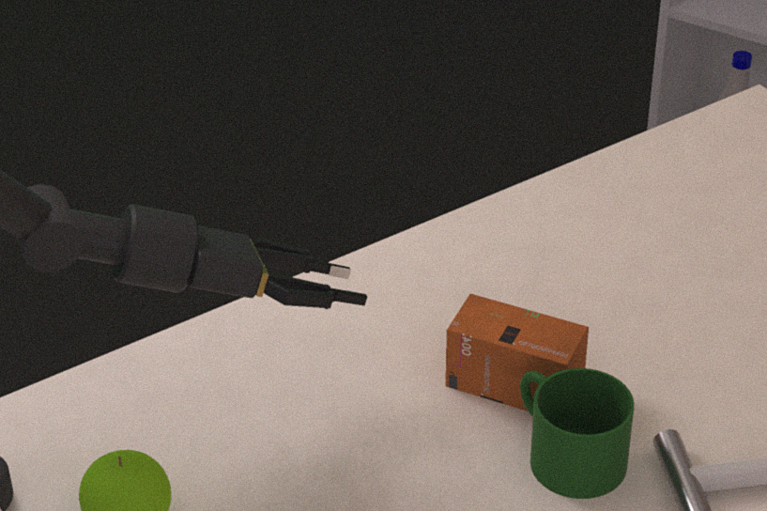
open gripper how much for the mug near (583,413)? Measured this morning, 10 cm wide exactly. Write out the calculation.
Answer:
Physical size = 10.0 cm (given)
No estimate is needed, so the answer is 10.0 cm.
